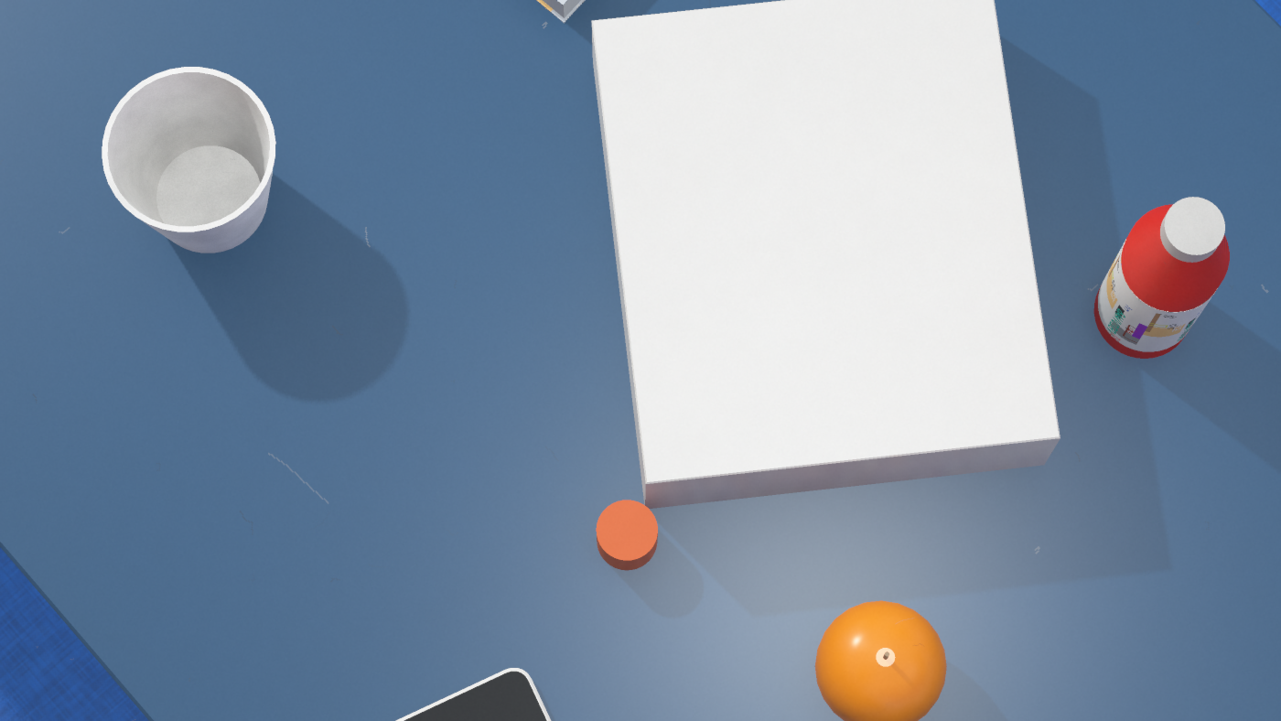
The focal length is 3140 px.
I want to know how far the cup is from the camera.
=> Around 5.6 feet.
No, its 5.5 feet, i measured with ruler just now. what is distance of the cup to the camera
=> That's 5.5 feet.
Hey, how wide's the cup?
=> 0.3 feet wide.
